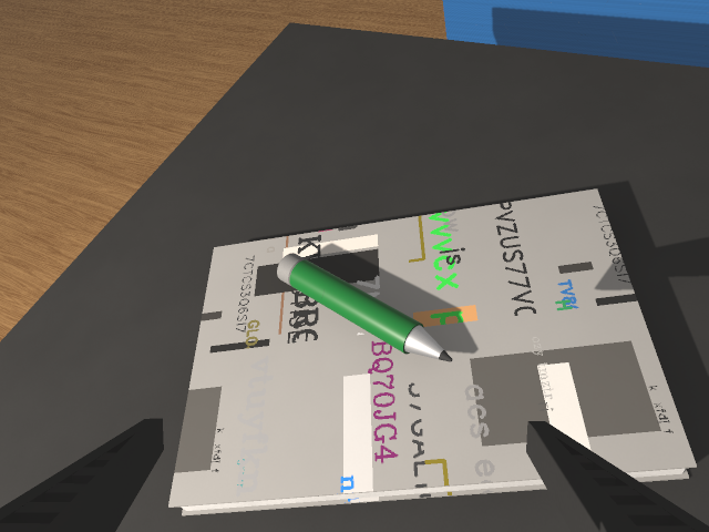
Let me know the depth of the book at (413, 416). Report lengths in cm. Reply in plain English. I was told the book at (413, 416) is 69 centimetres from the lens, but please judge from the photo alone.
Along the camera's viewing axis, the book at (413, 416) is 23.7 centimetres out.
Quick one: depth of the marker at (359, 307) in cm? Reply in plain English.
The distance from the camera to the marker at (359, 307) is 25.7 centimetres.
